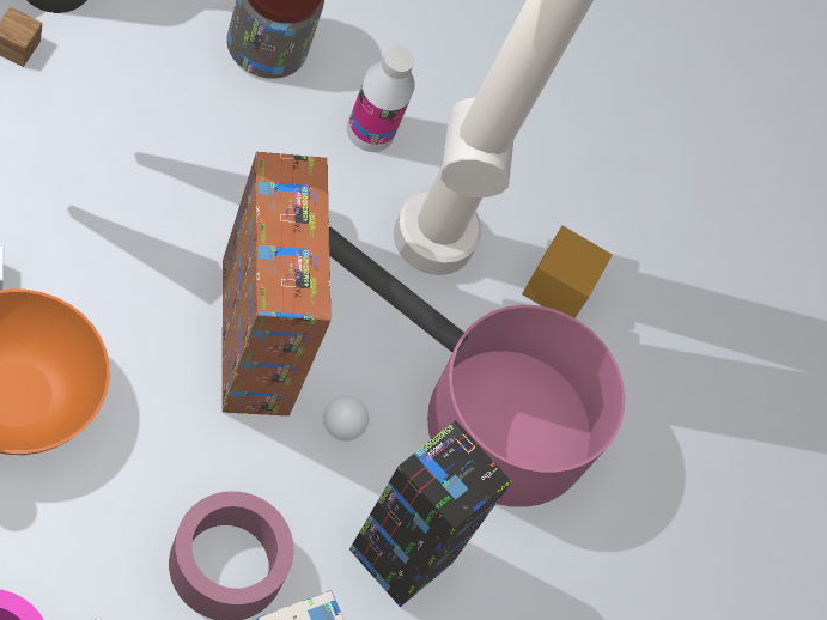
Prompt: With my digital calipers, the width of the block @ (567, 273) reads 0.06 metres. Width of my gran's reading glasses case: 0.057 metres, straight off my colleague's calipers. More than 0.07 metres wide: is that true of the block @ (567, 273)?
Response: No

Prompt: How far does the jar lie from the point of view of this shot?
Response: 2.02 metres

